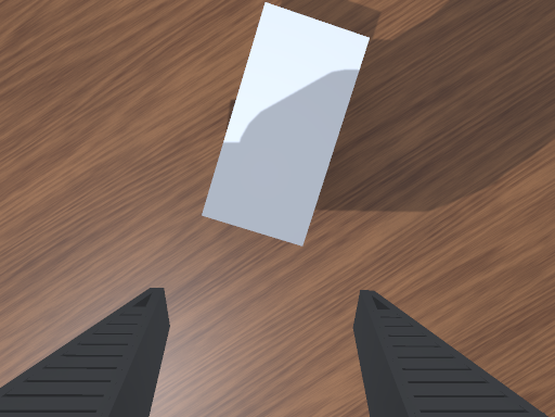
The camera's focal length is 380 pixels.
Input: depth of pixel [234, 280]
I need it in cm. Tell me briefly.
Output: 18.8 cm.
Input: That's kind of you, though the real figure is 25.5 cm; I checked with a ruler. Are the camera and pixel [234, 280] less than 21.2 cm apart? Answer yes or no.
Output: no
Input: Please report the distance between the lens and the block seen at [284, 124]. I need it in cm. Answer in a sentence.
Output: It's 20.5 cm away.
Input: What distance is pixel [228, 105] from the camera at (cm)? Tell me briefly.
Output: 24.4 cm.
